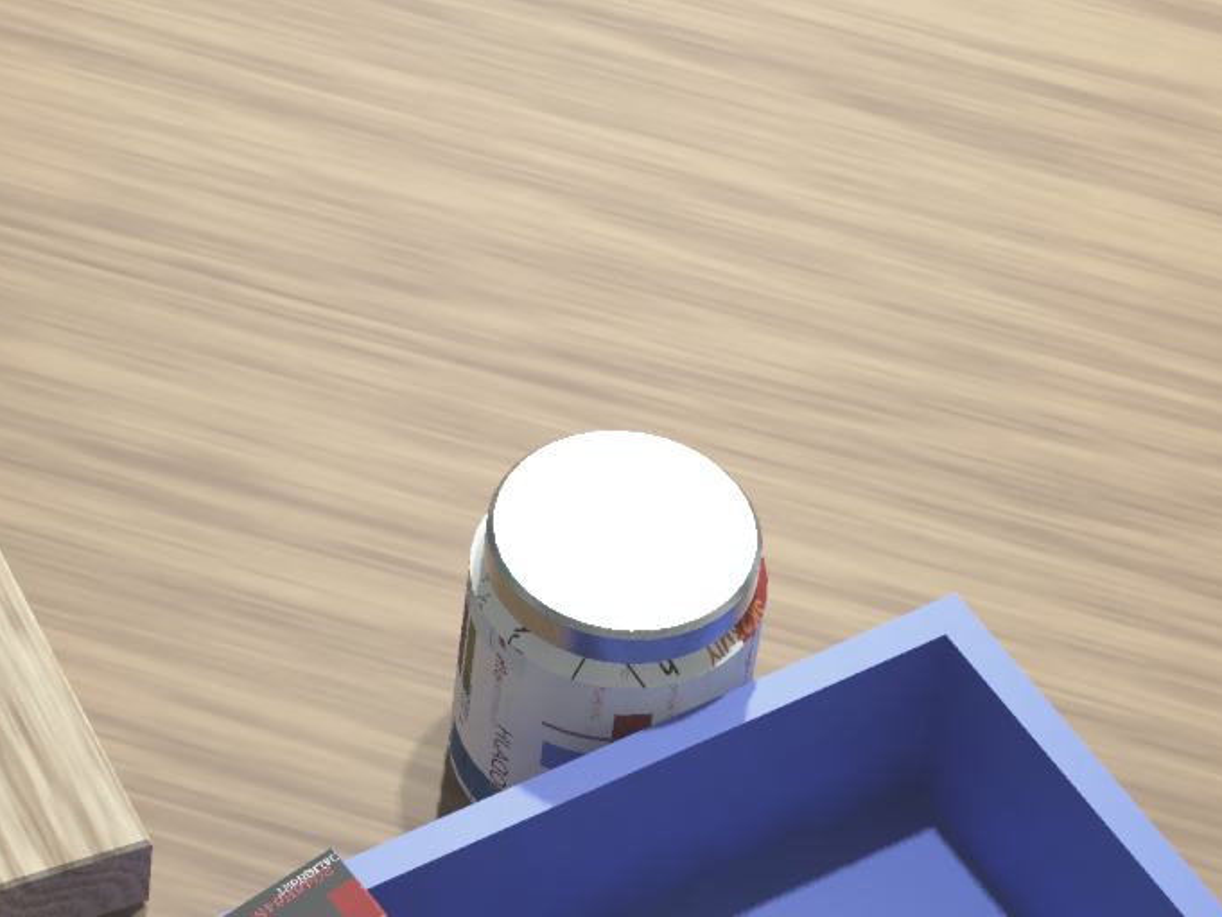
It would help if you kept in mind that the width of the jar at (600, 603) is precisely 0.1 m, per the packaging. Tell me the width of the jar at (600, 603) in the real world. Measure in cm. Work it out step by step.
Physical size = 10.0 cm (your figure)
So the width is 10.0 cm.
